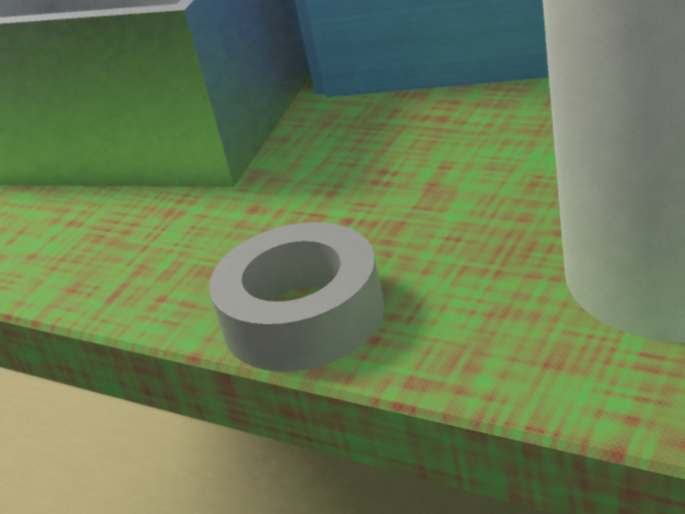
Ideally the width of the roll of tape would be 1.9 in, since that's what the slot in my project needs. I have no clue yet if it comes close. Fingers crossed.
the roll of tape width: 2 in
